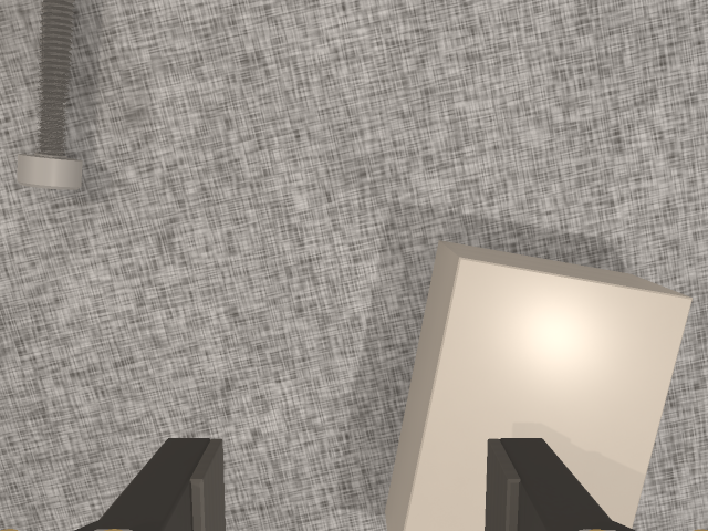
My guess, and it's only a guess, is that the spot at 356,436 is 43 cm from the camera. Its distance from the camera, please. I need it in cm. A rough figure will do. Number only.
38
